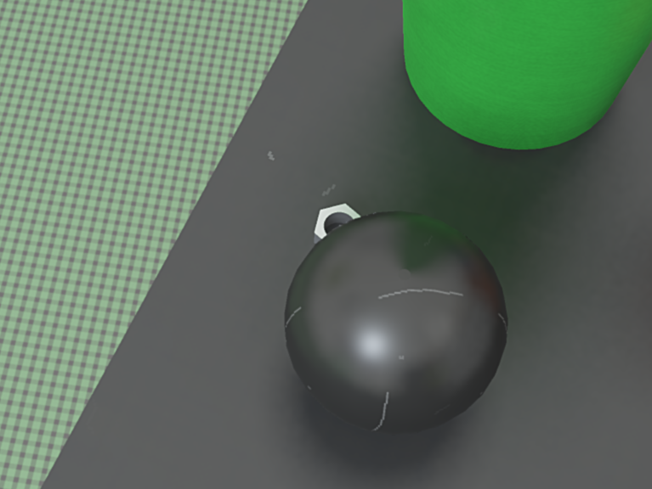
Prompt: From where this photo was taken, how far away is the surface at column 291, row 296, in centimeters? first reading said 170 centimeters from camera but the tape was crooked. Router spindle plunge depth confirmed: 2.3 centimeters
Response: 25.8

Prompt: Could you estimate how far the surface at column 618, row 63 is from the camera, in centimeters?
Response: 27.8

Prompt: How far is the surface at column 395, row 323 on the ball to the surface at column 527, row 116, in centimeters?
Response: 7.1

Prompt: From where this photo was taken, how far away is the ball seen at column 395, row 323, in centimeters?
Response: 24.3

